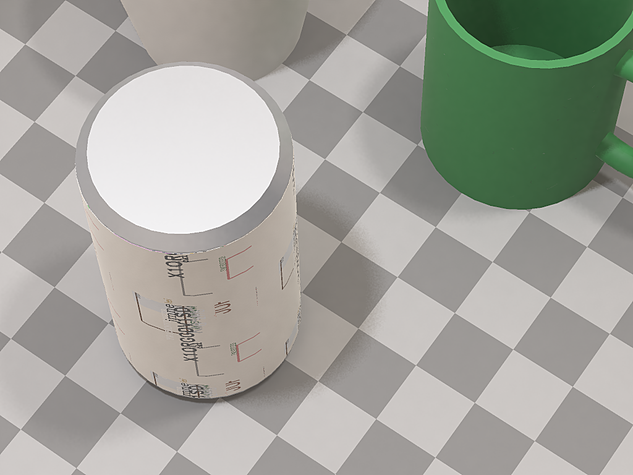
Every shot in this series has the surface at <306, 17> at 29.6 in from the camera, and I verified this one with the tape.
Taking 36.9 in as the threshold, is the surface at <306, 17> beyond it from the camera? no
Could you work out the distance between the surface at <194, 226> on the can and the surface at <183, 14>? approx. 4.9 in
